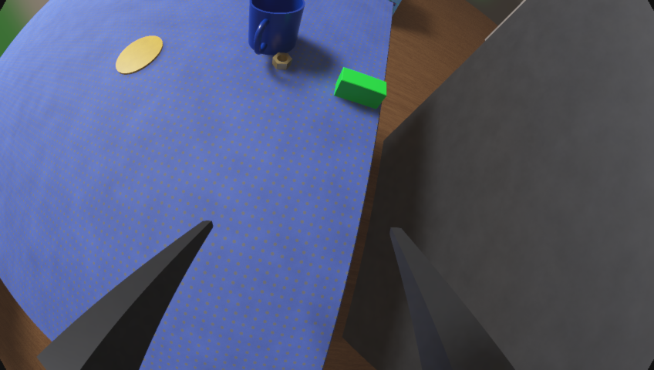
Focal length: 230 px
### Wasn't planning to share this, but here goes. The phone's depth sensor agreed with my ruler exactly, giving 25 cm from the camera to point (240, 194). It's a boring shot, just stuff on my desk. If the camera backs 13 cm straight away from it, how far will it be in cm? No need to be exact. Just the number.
38

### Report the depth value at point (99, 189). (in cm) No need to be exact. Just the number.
20

